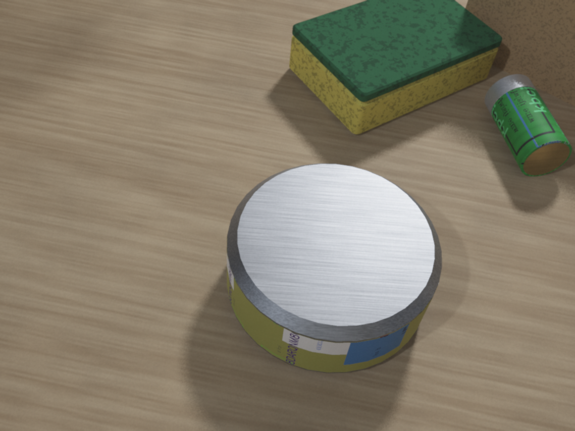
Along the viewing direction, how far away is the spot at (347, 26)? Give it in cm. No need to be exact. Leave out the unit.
34
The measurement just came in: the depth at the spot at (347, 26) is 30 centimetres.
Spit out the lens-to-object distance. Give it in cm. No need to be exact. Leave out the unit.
30
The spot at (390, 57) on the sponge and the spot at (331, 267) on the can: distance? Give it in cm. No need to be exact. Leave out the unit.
12
